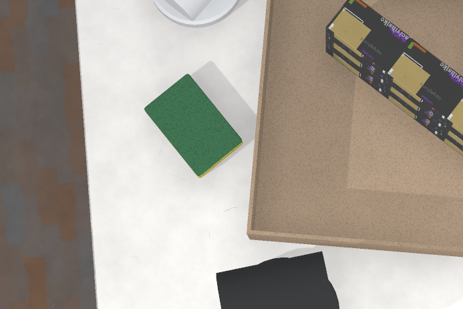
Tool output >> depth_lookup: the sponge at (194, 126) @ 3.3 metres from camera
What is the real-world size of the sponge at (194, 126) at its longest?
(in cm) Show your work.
Depth = 330.0 cm (as stated)
Edge pixels: (165, 91), (221, 160)
Size in the image = sqrt((221 - 165)^2 + (160 - 91)^2) = 89 px
Focal length: about 2270 px
True size = depth * size in the image / focal length = 330.0 * 89 / 2270 = 12.9 cm
